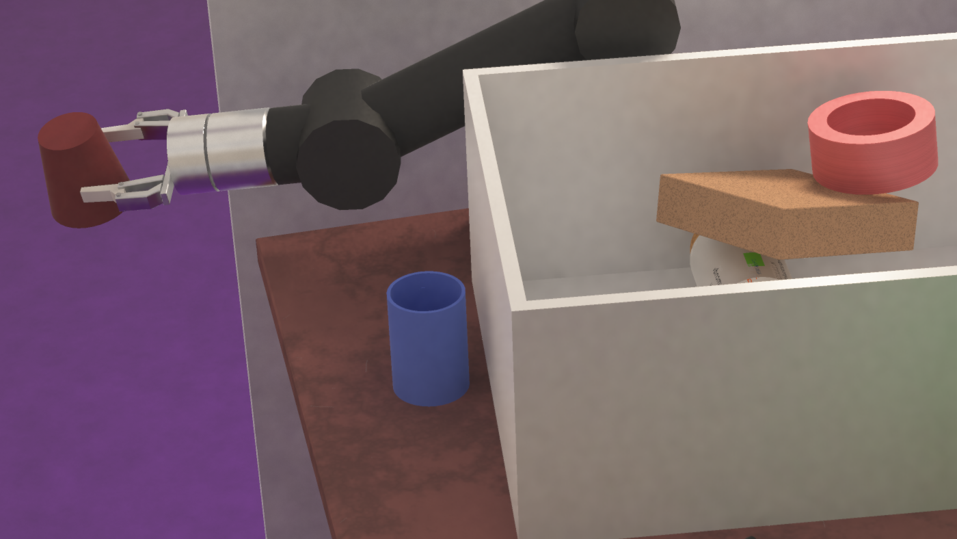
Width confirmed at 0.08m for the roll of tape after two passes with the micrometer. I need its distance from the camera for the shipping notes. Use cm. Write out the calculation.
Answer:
True size ≈ 8.0 cm (as stated)
Edge pixels: (810, 147), (936, 138)
Apparent size = √((936 − 810)² + (147 − 138)²) = 126 px
Focal length ≈ 2220 px
Distance = focal length × true size / apparent size = 2220 × 8.0 / 126 = 141.0 cm
